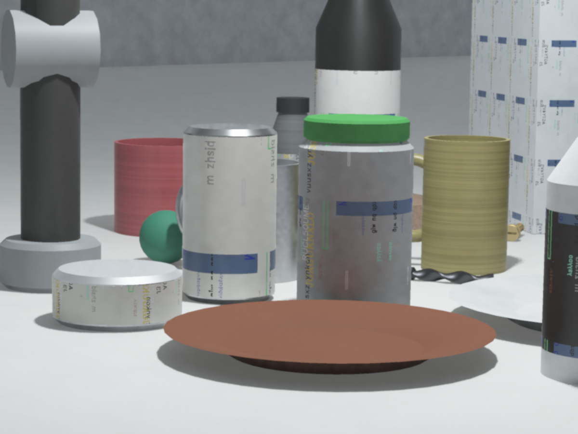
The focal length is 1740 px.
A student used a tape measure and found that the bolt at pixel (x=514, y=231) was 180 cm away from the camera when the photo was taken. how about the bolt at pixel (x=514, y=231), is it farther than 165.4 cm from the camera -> Yes.
